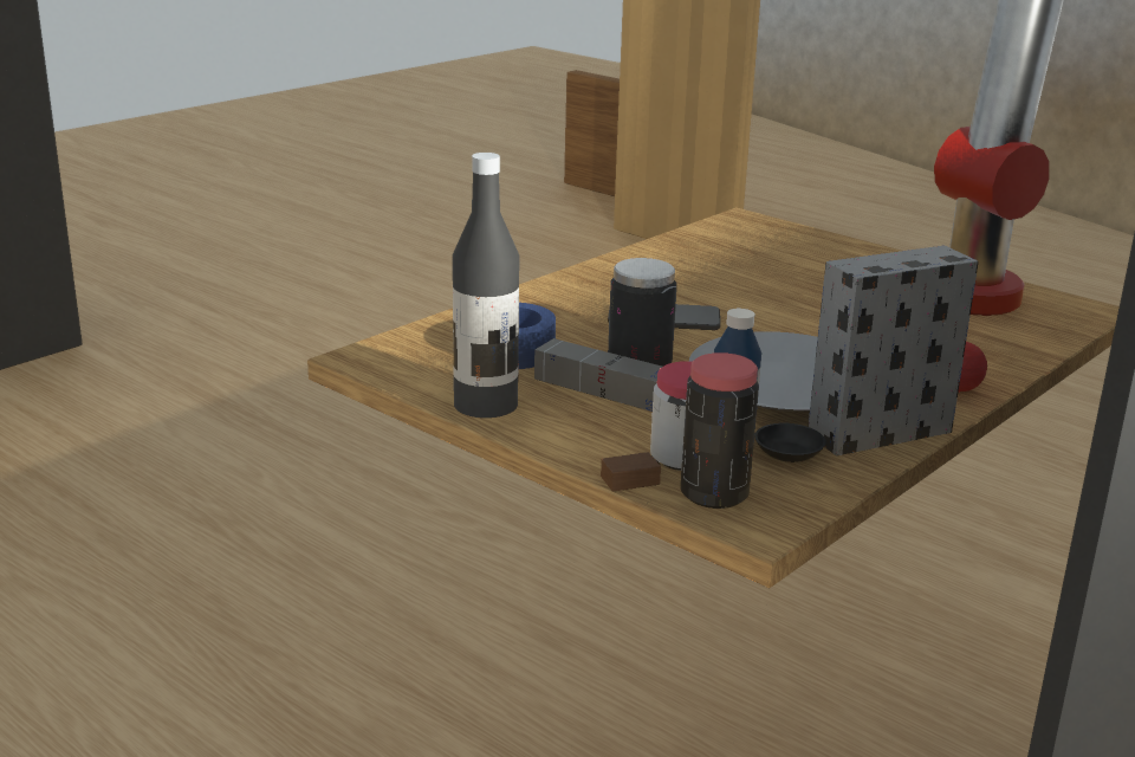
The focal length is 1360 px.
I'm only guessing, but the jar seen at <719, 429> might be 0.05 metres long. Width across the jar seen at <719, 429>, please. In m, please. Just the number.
0.07

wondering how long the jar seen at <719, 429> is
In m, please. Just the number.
0.16

